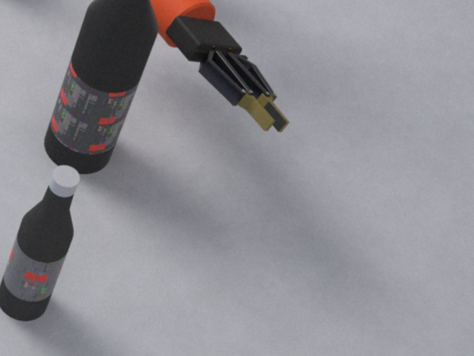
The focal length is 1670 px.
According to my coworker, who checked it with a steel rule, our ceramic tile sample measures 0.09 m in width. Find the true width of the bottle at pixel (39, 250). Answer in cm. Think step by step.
Depth ≈ 183.8 cm
Edge pixels: (17, 234), (67, 251)
Apparent span = sqrt((67 - 17)^2 + (251 - 234)^2) = 53 px
True span = depth * apparent span / focal length = 183.8 * 53 / 1670 = 5.8 cm
